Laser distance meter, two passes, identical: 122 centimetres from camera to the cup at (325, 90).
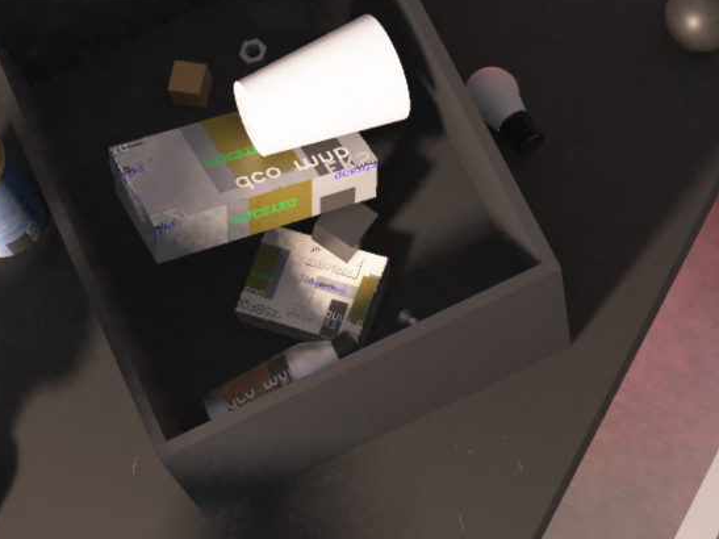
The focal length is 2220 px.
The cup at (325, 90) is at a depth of 122 centimetres.
